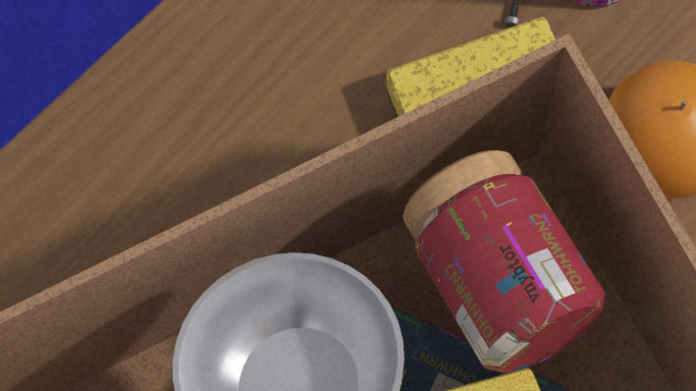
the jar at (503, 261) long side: 11 centimetres
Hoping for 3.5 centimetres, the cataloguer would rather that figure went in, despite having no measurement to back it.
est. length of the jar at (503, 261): 11 centimetres
